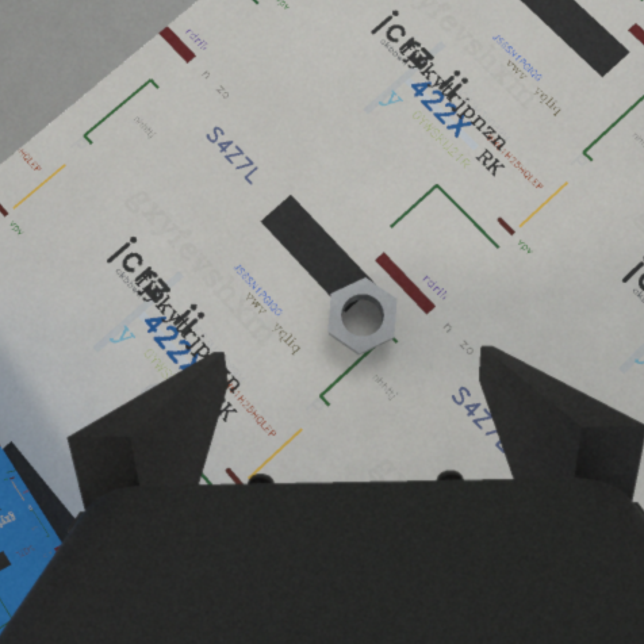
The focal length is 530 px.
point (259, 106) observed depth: 29 centimeters
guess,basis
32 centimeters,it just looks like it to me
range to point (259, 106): 29 centimeters
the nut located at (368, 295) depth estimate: 26 centimeters
